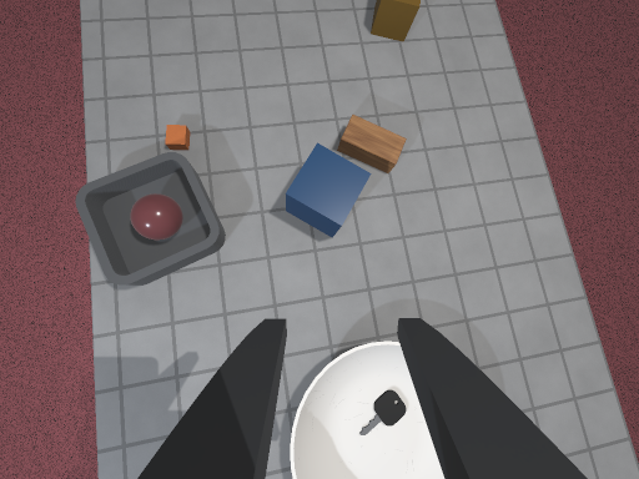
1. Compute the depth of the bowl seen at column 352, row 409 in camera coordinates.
28 centimeters
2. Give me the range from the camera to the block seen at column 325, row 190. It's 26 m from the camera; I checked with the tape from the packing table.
Roughly 26 centimeters. The 26 m figure must have the wrong number or unit.
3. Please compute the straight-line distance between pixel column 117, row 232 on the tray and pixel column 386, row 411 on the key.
31 centimeters
